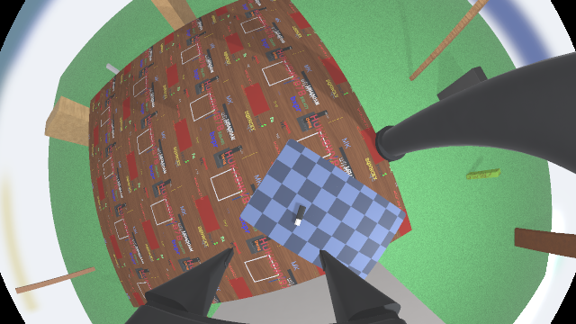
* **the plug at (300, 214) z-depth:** 0.427 m
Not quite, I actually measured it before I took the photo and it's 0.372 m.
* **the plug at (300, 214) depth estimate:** 0.372 m
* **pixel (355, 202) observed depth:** 0.379 m
